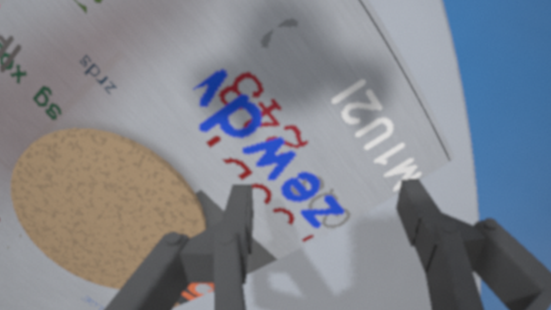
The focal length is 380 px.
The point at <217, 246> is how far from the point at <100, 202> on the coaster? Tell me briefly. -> Straight line: 89 mm.
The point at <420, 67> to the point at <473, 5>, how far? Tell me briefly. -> Estimated: 991 mm.
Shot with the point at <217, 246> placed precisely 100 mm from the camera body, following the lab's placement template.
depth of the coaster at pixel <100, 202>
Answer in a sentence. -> It's 161 mm away.
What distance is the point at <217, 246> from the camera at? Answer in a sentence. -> The camera is 100 mm from the point at <217, 246>.
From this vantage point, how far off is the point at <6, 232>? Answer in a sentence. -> The camera is 177 mm from the point at <6, 232>.
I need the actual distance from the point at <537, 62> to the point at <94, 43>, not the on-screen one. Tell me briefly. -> 1280 mm
